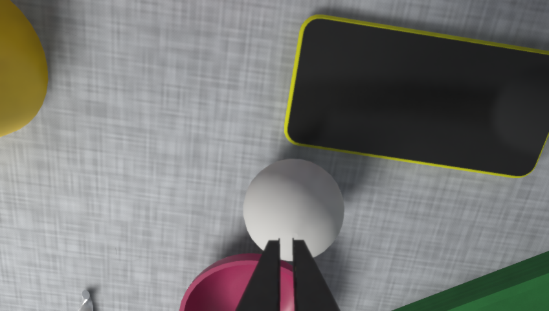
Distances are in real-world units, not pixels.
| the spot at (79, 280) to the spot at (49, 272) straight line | 0.022 meters. |
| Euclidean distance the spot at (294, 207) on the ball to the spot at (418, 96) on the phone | 0.095 meters. |
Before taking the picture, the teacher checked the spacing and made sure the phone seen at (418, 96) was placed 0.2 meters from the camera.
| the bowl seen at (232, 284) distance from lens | 0.248 meters. |
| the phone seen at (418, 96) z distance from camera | 0.2 meters. |
